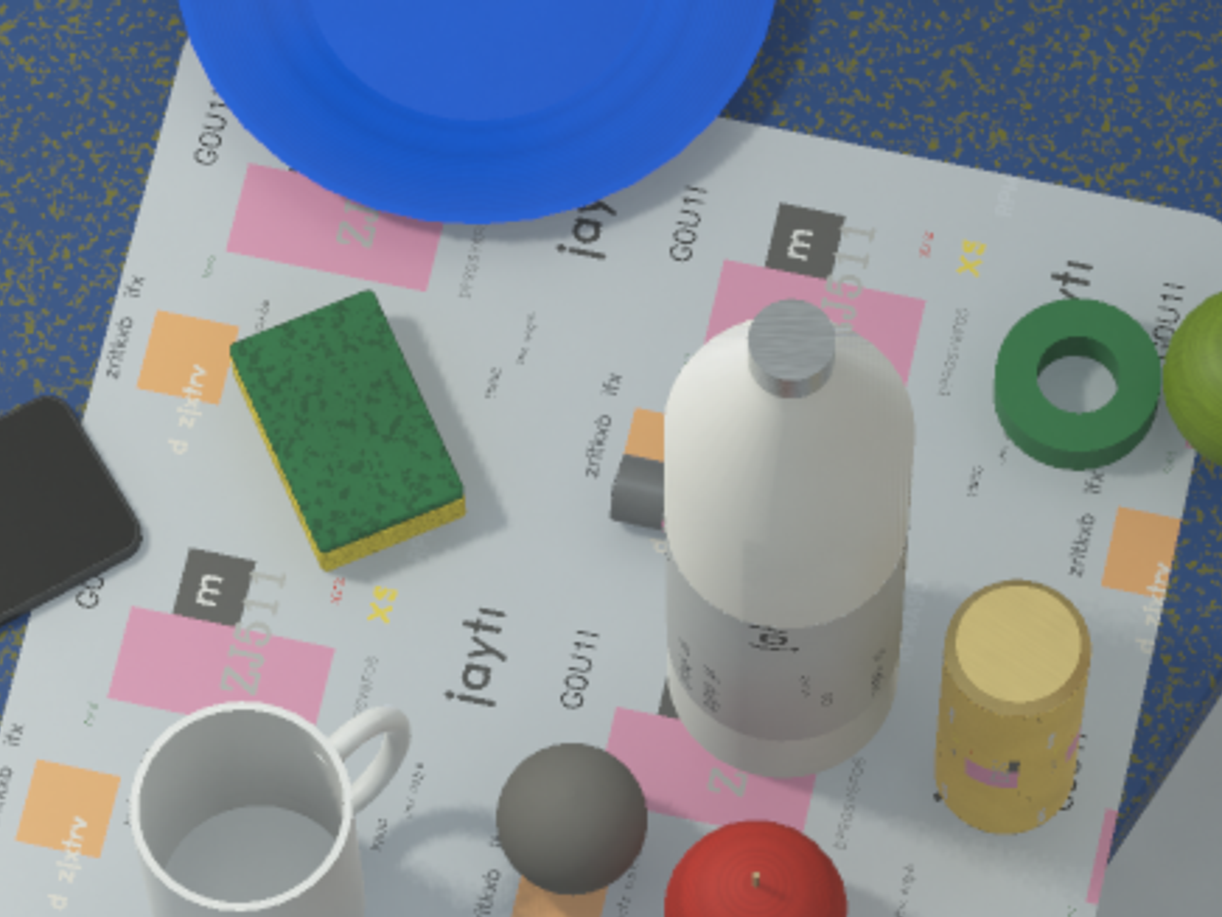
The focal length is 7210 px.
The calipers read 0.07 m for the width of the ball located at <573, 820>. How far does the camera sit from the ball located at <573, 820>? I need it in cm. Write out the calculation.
Actual size: about 7.0 cm, as given
Edge pixels: (497, 818), (646, 818)
Size in the image = 646 - 497 = 149 px
Distance from the camera = focal length * actual size / size in the image = 7210 * 7.0 / 149 = 338.7 cm
